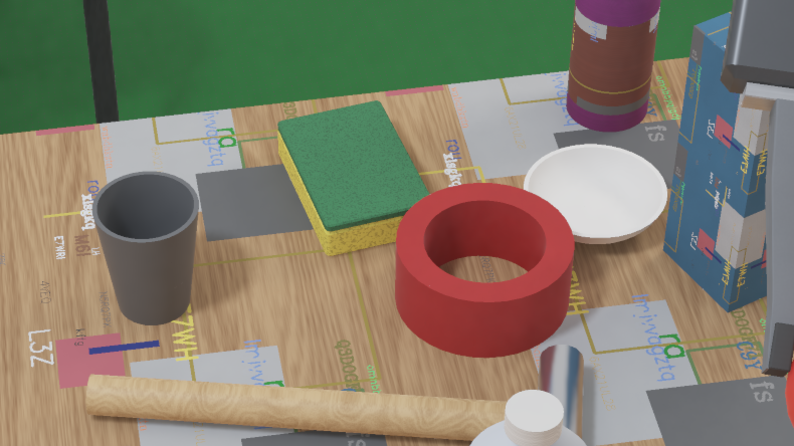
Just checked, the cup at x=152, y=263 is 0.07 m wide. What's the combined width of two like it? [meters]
That comes to 0.14 m.
